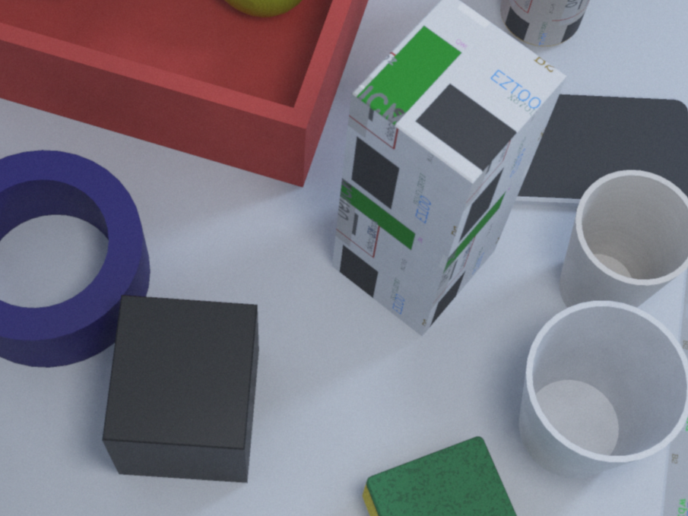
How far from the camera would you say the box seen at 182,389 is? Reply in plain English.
Approximately 64.3 centimeters.
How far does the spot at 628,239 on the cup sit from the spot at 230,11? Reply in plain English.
Straight line: 28.8 centimeters.
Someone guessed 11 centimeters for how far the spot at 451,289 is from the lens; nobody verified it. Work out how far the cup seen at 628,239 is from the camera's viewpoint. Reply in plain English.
Its depth is about 74 centimeters.
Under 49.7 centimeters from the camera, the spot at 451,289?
No.
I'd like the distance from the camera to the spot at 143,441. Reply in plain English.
Its depth is about 63.2 centimeters.
